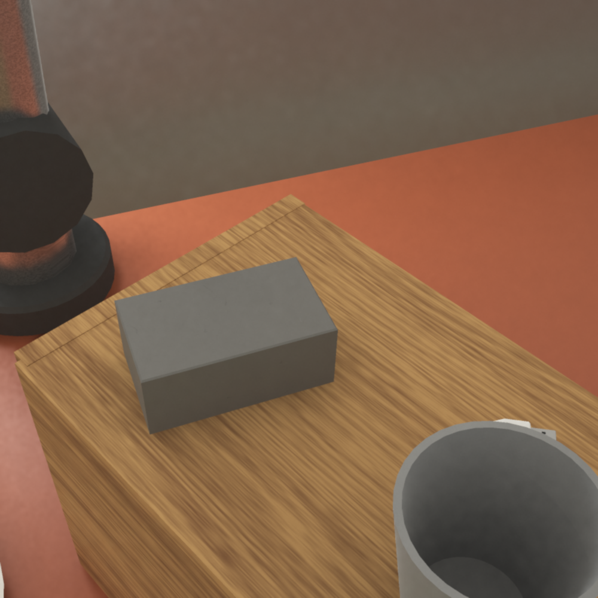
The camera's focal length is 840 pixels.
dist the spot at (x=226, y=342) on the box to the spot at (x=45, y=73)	575 millimeters
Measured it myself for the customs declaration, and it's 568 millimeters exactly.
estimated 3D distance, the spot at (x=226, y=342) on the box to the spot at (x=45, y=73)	568 millimeters
